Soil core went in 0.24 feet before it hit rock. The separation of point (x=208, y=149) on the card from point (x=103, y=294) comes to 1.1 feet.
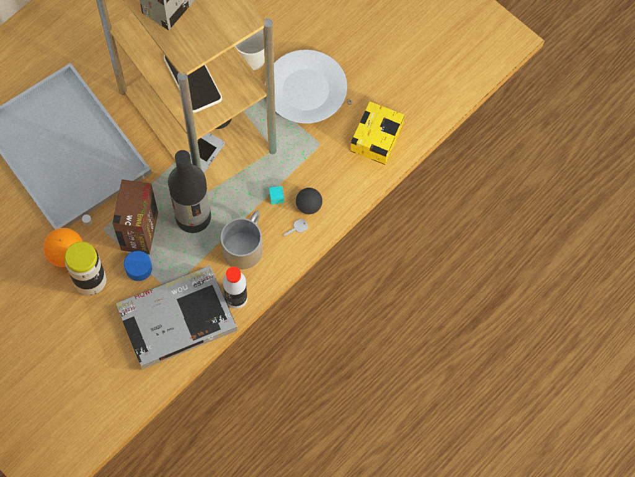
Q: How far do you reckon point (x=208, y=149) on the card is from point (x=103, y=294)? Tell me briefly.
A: Taking depth into account, point (x=208, y=149) on the card and point (x=103, y=294) are 1.1 feet apart.
